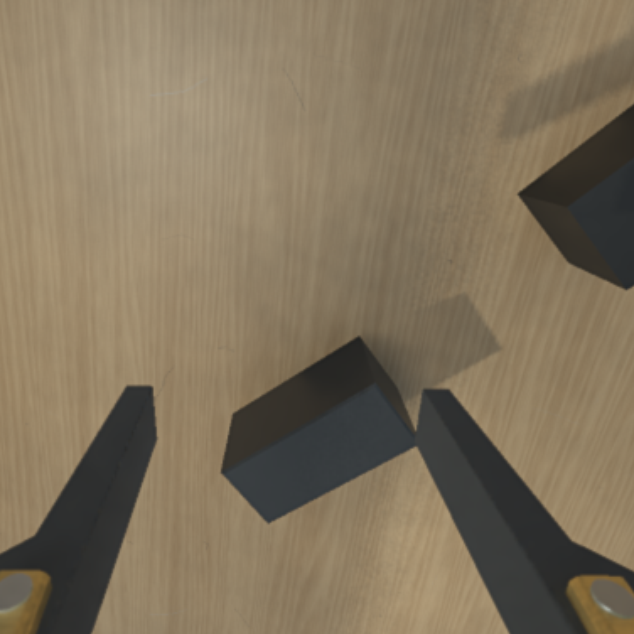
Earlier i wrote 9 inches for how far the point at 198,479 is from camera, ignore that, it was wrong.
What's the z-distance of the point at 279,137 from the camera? 7 inches.
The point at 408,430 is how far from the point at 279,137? 5 inches.
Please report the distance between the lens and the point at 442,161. 8 inches.
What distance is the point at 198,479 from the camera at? 10 inches.
